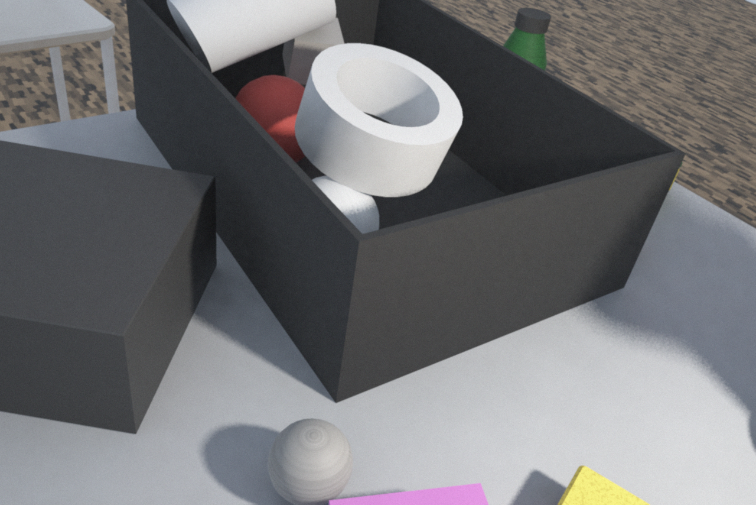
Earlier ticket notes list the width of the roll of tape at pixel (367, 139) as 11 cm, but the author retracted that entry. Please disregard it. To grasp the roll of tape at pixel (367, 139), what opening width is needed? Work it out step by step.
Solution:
Distance from the camera ≈ 46.3 cm
Opposite edges: (306, 86), (445, 155)
Apparent span = √((445 - 306)² + (155 - 86)²) = 155 px
Focal length ≈ 680 px
Actual span = distance from the camera · apparent span / focal length = 46.3 · 155 / 680 = 10.6 cm
